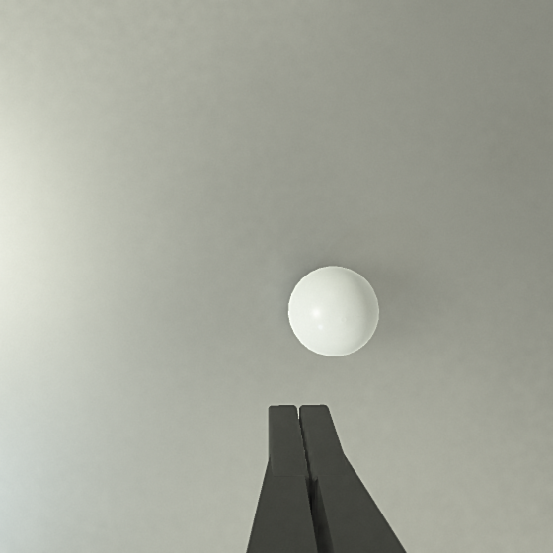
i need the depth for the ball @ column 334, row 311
about 21.7 centimeters
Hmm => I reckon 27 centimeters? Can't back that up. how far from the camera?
about 21.7 centimeters
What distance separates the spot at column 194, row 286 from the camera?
about 25.2 centimeters
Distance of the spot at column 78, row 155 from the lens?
about 24 centimeters
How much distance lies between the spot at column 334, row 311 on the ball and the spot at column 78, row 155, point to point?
about 14.3 centimeters
